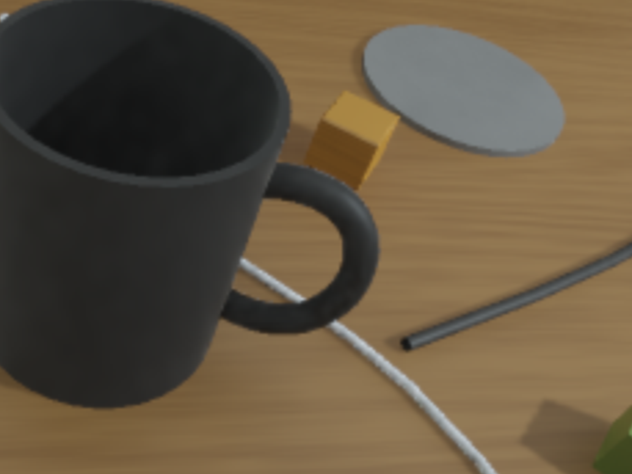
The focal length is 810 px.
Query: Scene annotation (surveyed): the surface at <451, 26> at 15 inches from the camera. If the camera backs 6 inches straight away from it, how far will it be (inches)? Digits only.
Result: 21
